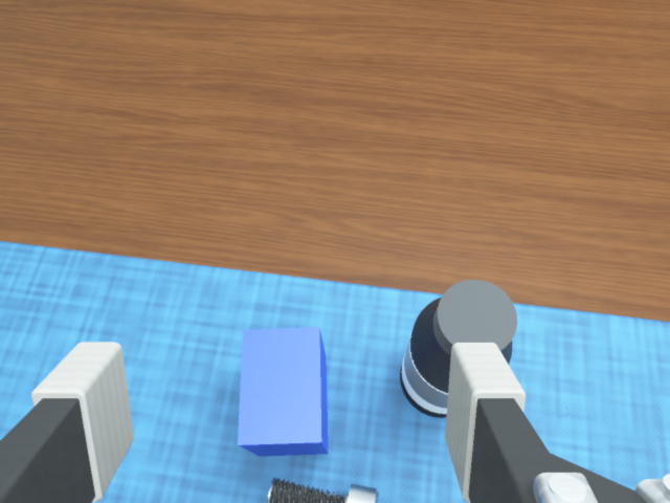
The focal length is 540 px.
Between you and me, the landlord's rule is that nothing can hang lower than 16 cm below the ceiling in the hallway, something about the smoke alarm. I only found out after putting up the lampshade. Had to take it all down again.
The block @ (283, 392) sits 24.7 cm from the camera.
